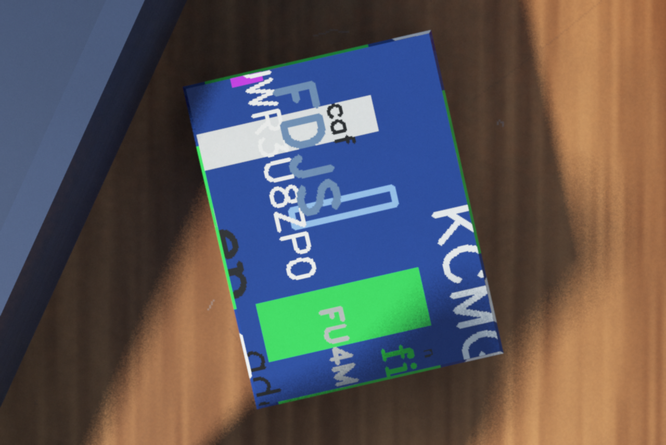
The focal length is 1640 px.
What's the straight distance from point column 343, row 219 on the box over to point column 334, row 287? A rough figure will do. around 0.02 m
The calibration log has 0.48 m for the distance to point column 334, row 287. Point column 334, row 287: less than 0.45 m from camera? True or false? false
